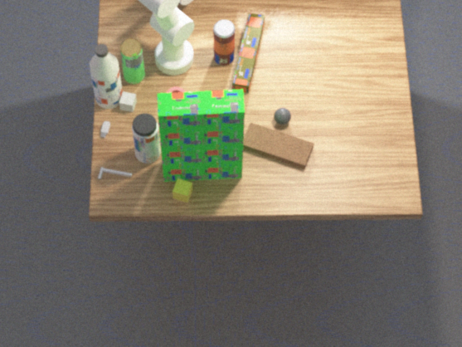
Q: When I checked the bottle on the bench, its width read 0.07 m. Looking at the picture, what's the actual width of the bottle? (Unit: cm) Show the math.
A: Physical size ≈ 7.0 cm (your figure)
Answer: 7.0 cm
